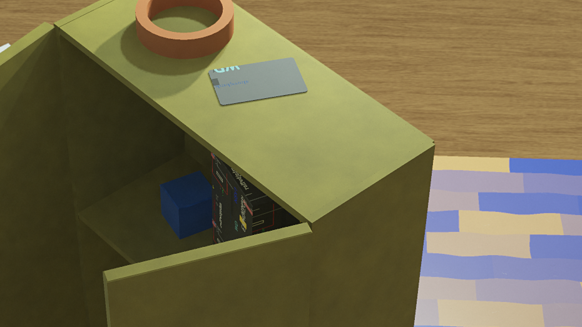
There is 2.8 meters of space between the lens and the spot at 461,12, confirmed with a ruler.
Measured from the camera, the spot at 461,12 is 2.8 meters away.
